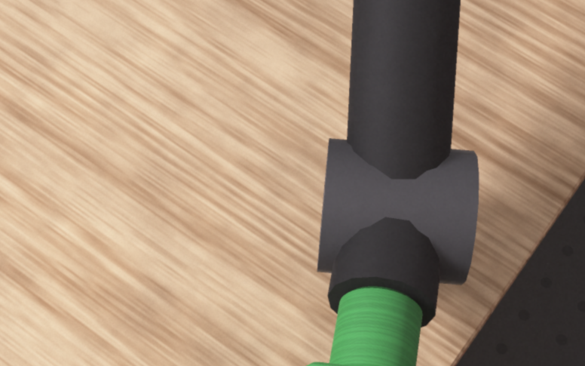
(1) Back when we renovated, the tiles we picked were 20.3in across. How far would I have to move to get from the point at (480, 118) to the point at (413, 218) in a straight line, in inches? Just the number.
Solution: 7.8
